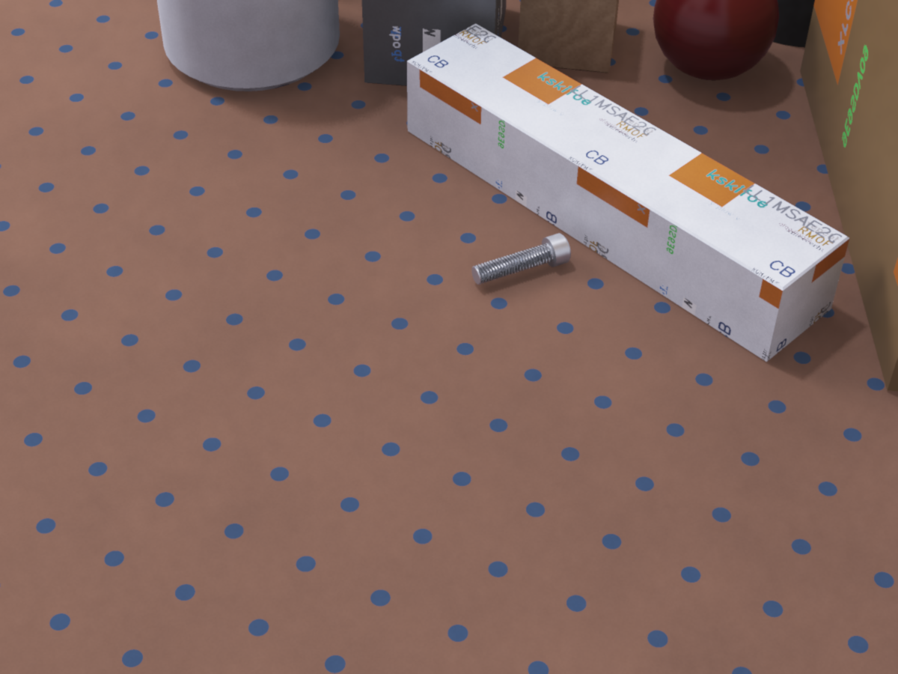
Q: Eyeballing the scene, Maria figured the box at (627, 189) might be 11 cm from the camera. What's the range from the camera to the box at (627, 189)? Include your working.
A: Actual span ≈ 5.5 cm
Endpoints: (584, 244), (653, 125)
Span in pixels = √((653 - 584)² + (244 - 125)²) = 138 px
Focal length ≈ 1510 px
Distance = focal length · actual span / span in pixels = 1510 · 5.5 / 138 = 60.2 cm
